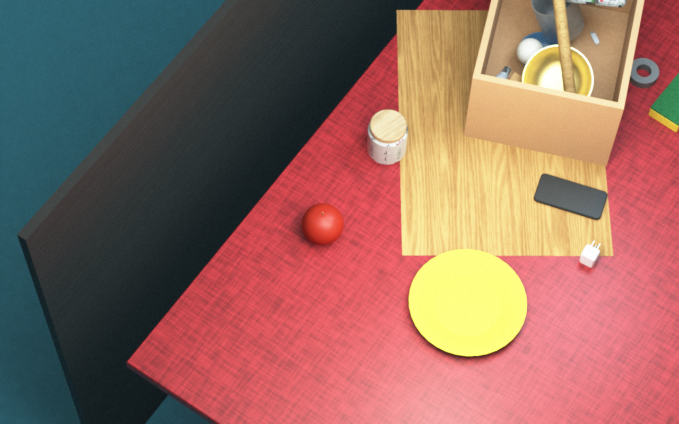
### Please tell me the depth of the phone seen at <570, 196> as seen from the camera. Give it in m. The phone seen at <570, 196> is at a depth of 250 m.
That 250 m doesn't fit this picture. I'd estimate 3.41 m.

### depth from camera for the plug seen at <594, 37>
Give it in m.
3.6 m

